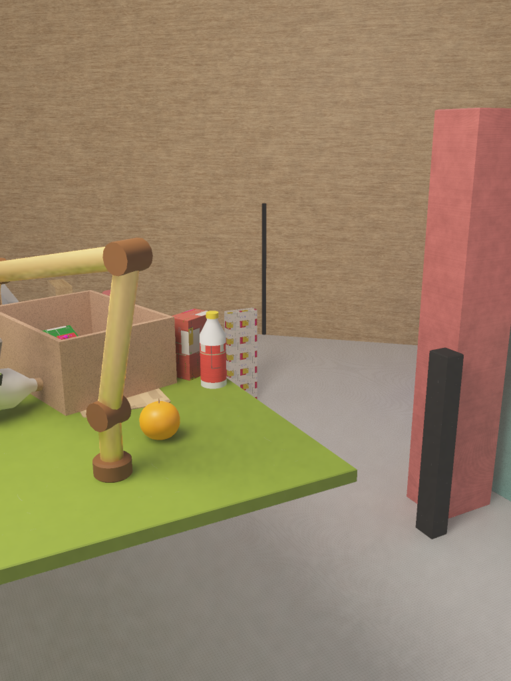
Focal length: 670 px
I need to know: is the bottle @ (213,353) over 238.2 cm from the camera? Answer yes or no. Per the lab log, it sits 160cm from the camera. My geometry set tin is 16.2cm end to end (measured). no
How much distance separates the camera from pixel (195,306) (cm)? That's 511 cm.
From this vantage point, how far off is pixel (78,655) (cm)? Depth: 193.8 cm.
